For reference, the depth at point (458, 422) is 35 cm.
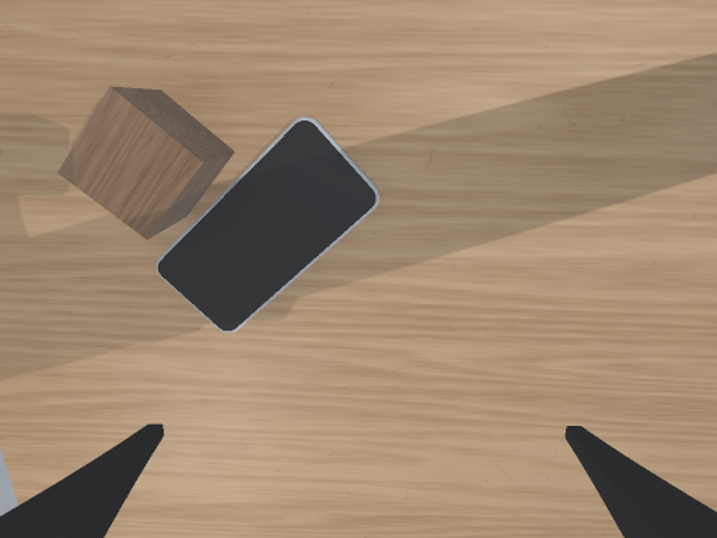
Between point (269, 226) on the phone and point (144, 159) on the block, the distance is 8 cm.
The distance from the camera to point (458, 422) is 35 cm.
